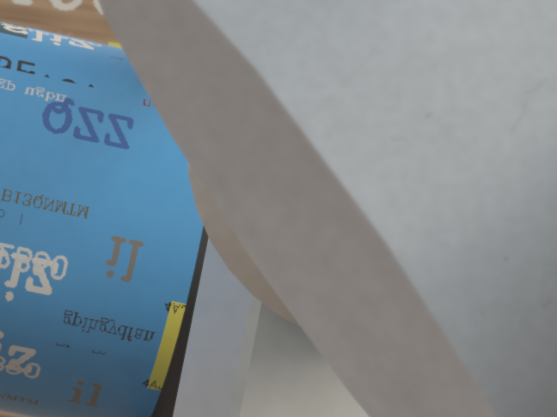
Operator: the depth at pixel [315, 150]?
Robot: Depth: 7 inches.
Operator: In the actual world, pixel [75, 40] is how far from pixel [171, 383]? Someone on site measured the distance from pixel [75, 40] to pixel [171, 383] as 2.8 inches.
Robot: 2.8 inches
